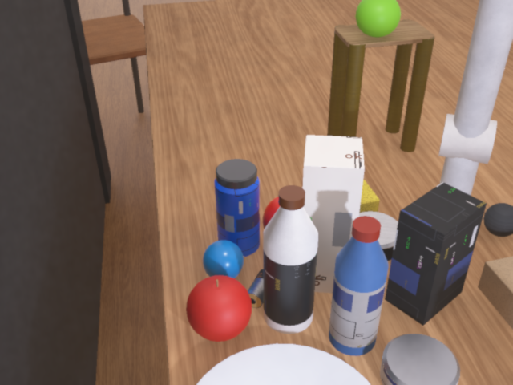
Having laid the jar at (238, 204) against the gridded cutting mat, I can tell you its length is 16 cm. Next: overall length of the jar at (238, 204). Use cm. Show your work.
True size ≈ 16.0 cm (your figure)
So the length is 16.0 cm.
